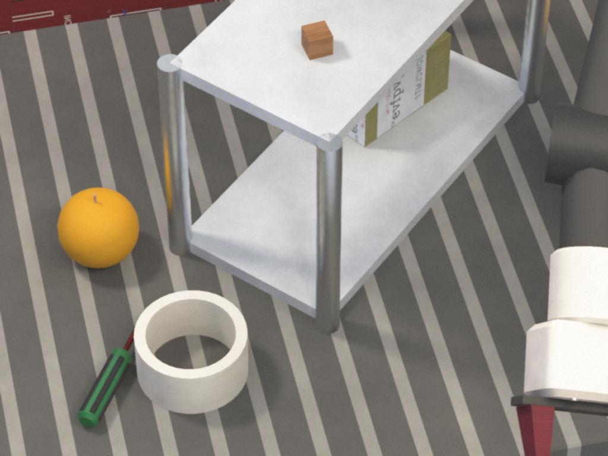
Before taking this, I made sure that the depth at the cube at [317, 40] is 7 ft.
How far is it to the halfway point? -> 3.5 ft
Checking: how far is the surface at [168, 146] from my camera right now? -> 7.3 ft
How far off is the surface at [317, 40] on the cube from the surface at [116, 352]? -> 1.2 ft
